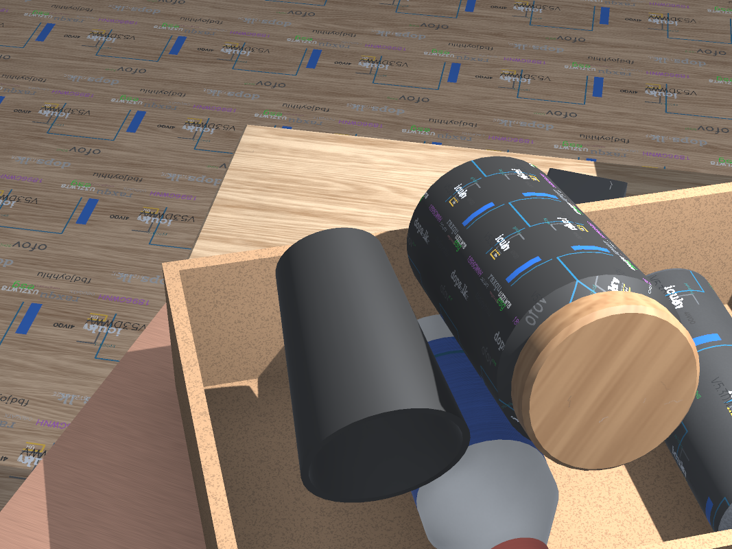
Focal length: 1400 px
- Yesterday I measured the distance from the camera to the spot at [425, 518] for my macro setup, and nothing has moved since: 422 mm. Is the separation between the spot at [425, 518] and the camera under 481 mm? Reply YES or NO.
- YES
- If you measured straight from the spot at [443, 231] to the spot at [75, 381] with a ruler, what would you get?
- 857 mm
